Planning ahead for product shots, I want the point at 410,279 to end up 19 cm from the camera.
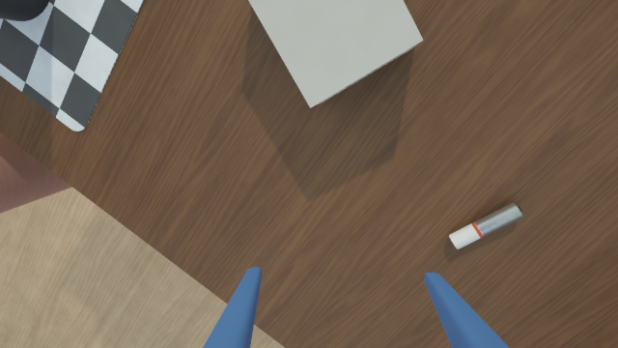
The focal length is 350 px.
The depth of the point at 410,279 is 24.9 cm.
